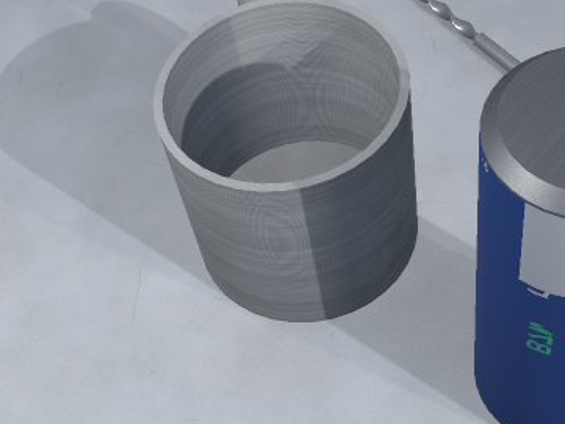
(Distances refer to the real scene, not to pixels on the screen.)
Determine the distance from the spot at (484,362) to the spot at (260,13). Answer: Estimated: 138 millimeters.
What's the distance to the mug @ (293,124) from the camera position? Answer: 420 millimeters.
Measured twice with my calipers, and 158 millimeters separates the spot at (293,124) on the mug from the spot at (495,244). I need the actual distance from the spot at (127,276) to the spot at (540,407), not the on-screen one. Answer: 162 millimeters
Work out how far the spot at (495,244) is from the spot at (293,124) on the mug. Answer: 158 millimeters, as you mentioned.
